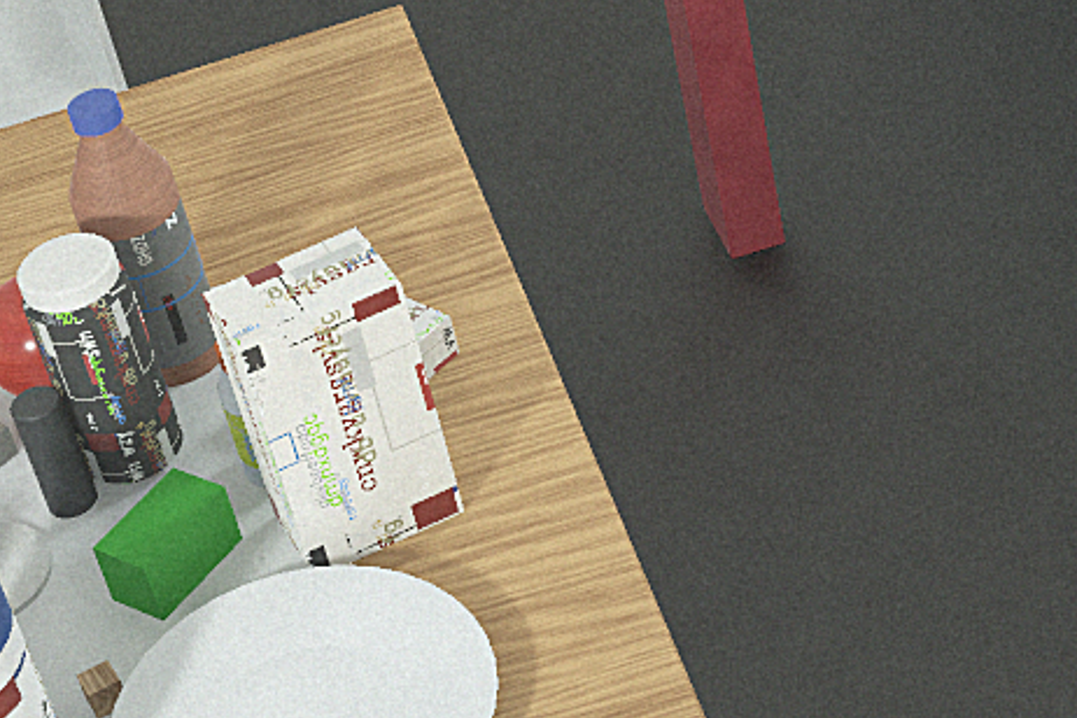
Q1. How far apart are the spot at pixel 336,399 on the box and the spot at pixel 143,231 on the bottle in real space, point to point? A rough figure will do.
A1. 0.2 metres.

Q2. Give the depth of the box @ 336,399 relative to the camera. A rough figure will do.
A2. 1.4 metres.

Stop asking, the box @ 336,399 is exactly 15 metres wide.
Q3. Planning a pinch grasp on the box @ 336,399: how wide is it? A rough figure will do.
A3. About 0.1 metres, going by the photo. Is 15 metres a typo?

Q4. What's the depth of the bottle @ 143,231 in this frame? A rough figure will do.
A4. 1.6 metres.

